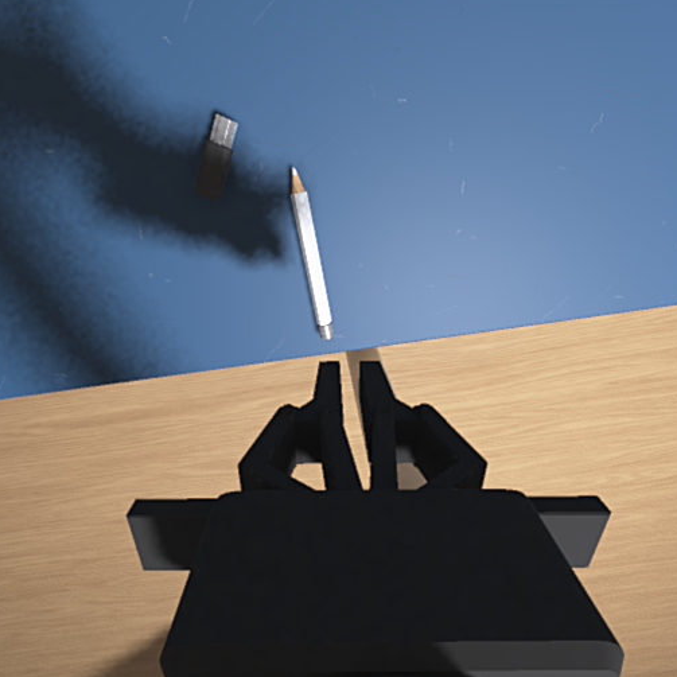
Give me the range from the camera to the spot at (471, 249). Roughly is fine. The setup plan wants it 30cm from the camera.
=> 26cm
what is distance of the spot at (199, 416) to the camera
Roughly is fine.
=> 115cm
